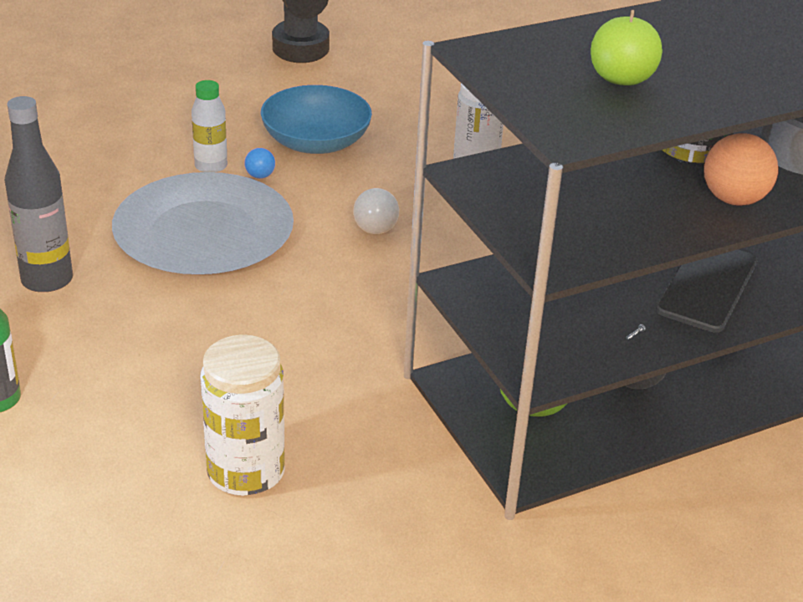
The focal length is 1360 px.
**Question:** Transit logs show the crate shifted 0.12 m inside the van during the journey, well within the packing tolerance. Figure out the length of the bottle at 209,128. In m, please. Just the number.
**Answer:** 0.12

